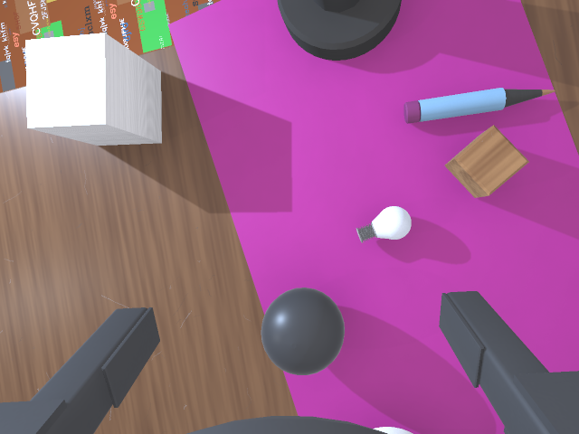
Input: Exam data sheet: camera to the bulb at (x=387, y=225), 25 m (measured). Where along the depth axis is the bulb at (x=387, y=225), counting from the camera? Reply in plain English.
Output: 25 m can't be right. It looks like about 0.221 m.
